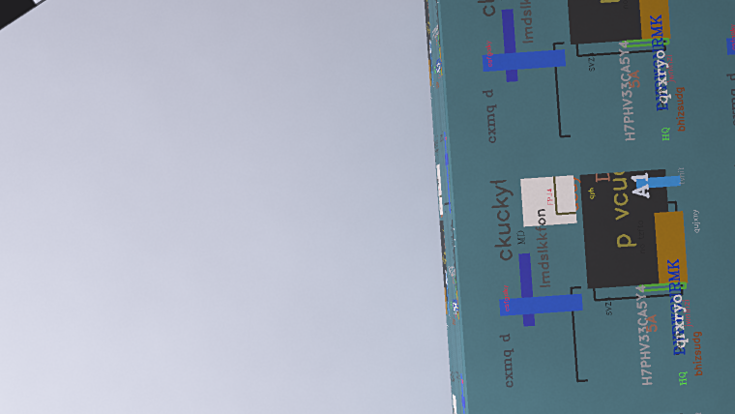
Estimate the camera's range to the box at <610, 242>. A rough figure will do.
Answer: 84 centimetres
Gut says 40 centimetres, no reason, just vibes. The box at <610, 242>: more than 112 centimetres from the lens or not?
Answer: no
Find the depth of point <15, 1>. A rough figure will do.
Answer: 150 centimetres
